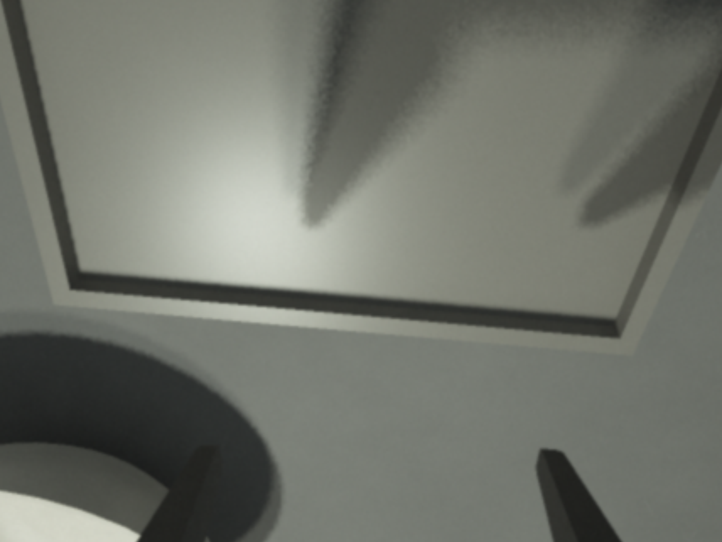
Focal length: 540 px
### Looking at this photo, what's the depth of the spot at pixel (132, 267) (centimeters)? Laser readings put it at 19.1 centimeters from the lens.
19.1 centimeters

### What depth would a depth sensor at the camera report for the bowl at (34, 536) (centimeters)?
27.6 centimeters

